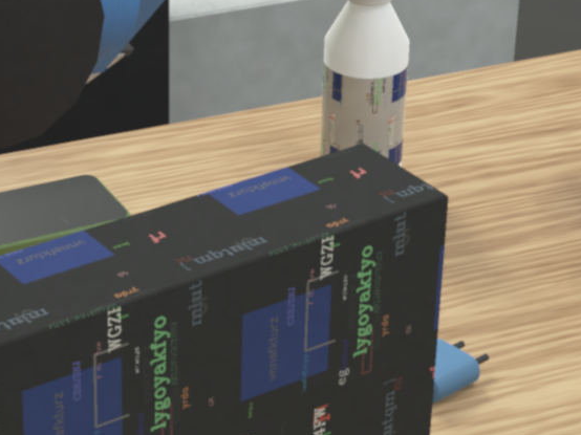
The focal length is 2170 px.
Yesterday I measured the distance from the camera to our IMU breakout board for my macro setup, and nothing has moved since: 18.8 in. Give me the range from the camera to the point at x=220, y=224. Around 33 in
